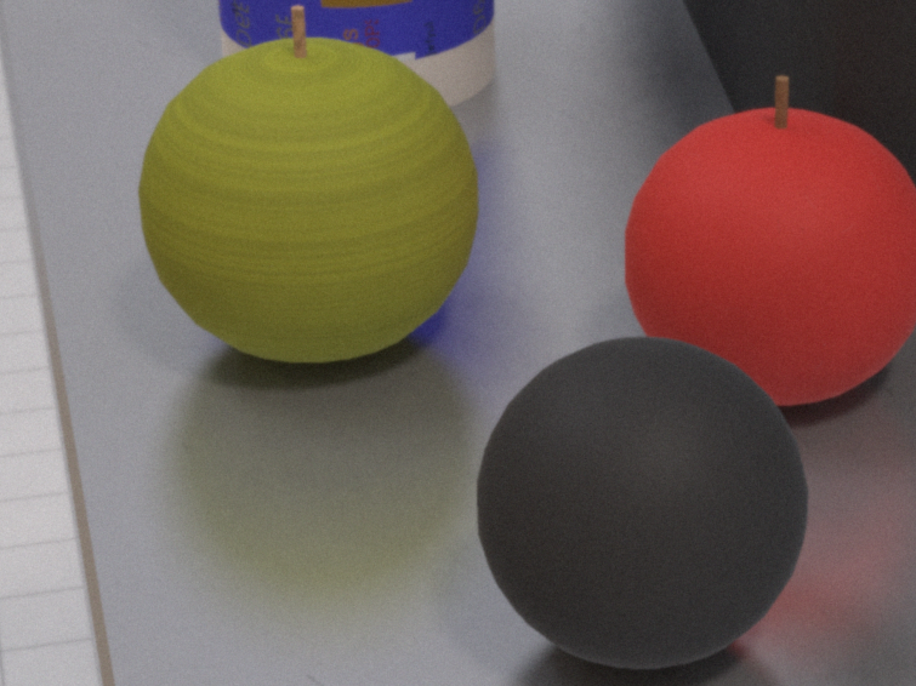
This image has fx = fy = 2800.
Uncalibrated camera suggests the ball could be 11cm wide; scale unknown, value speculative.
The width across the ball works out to 5.5cm.
